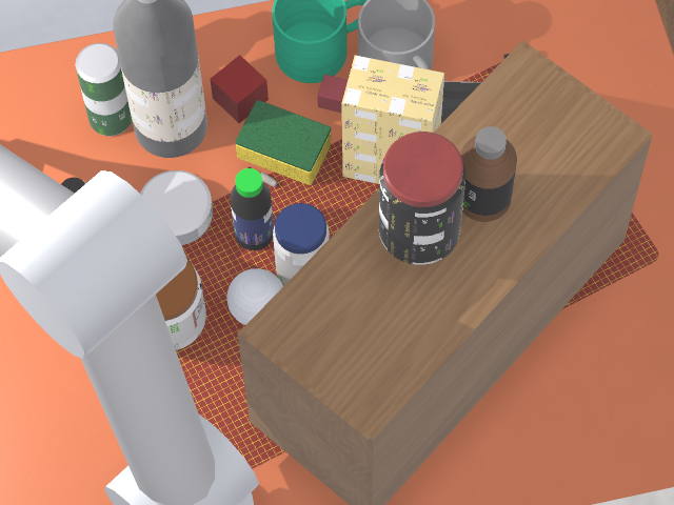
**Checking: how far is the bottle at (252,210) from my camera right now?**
2.29 m.

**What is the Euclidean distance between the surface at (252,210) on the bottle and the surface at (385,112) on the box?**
0.19 m.

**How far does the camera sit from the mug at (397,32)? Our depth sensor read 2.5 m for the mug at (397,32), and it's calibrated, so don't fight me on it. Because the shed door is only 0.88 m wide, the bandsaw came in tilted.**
2.5 m.

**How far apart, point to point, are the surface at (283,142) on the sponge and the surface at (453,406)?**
0.4 m.

